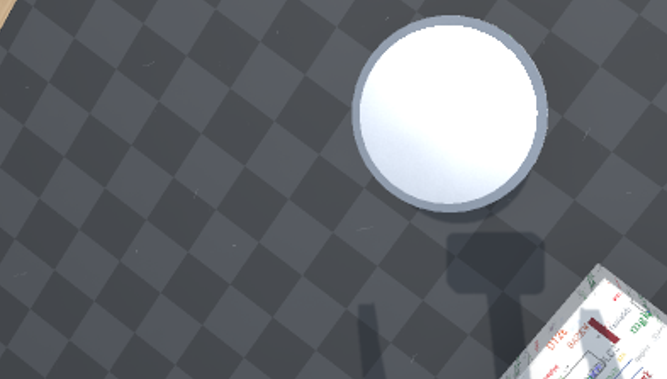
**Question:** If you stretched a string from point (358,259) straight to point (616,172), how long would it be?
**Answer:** roughly 144 mm

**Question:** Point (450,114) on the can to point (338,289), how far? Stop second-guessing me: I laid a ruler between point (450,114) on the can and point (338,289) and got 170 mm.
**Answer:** 170 mm

